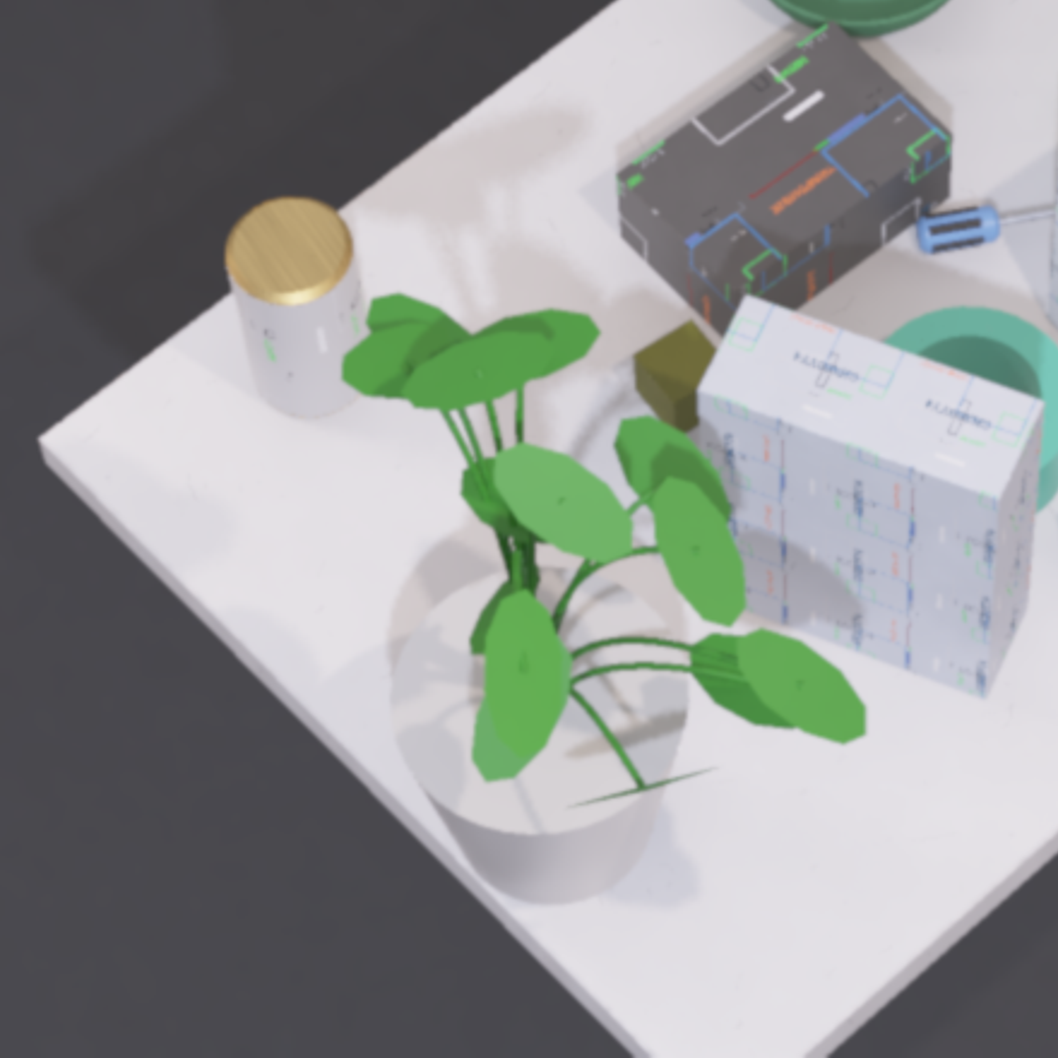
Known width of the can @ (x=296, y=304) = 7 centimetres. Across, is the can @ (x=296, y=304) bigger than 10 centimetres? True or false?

False

